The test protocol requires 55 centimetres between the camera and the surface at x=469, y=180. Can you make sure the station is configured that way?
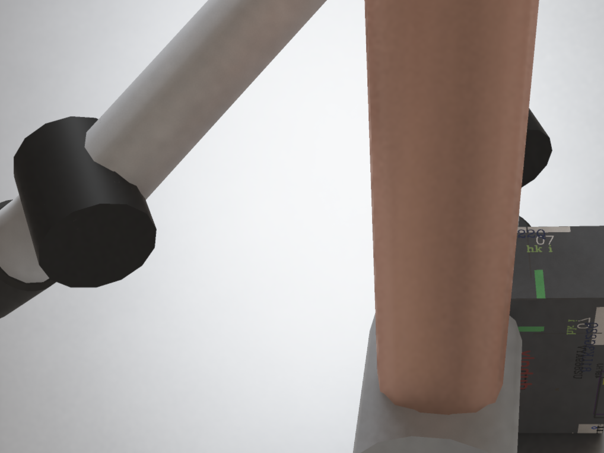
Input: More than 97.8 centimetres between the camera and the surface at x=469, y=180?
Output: No
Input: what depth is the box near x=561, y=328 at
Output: 89.9 centimetres
